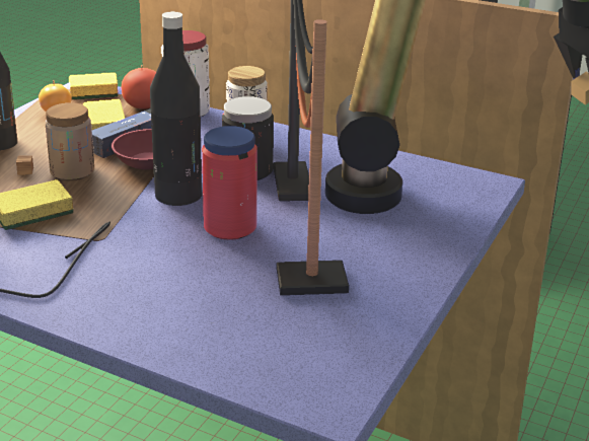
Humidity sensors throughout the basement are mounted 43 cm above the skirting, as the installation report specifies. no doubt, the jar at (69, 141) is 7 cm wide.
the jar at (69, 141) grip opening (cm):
7
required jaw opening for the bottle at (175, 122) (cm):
7
